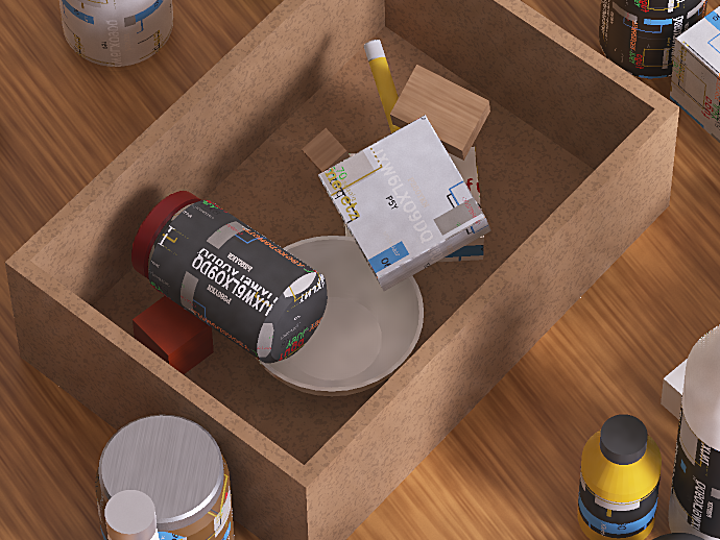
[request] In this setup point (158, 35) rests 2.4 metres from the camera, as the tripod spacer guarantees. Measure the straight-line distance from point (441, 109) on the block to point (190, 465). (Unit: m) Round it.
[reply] It comes to 0.3 metres.
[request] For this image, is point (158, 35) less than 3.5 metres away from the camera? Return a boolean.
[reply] True
